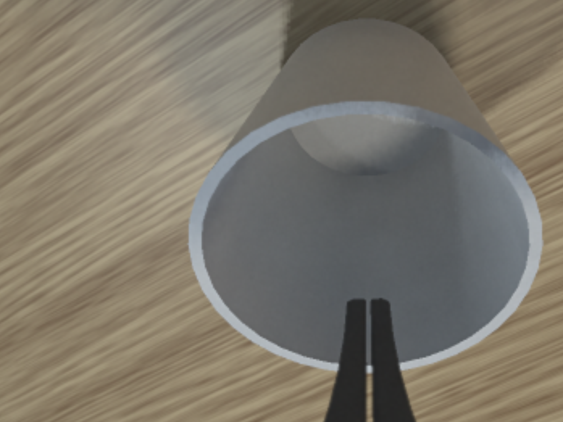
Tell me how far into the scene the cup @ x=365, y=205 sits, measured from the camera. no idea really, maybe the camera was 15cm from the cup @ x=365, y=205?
Depth: 23cm.
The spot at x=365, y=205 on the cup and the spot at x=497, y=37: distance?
7cm or so.
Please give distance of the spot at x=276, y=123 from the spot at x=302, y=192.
It comes to 8cm.
